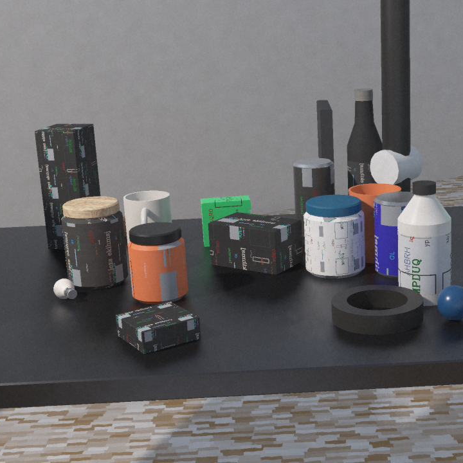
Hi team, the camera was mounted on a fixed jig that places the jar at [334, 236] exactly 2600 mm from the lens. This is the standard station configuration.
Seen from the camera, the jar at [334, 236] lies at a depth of 2600 mm.
